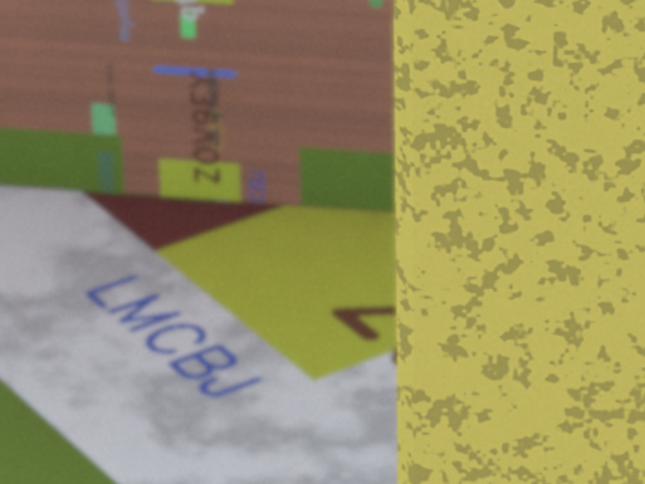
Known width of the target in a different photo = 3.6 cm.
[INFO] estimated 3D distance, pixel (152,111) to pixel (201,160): 1.6 cm
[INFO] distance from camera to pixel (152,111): 98.4 cm
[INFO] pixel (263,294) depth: 96 cm
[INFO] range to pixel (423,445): 49.4 cm
